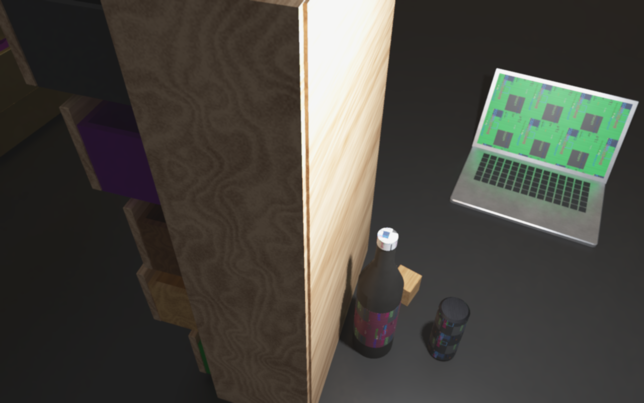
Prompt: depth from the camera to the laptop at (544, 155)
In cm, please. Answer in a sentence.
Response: The laptop at (544, 155) is at a depth of 133.5cm.

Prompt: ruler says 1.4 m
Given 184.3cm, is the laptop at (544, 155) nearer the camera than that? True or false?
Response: True.

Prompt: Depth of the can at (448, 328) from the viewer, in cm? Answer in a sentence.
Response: The distance between the lens and the can at (448, 328) is 93.6cm.

